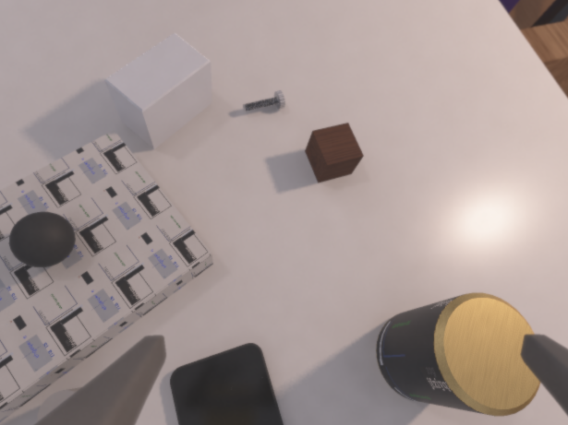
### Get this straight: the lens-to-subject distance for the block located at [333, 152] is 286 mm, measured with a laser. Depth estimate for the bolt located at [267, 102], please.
319 mm.

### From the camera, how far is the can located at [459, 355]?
187 mm.

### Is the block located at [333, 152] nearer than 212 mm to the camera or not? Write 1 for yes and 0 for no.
0

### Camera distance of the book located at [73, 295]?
228 mm.

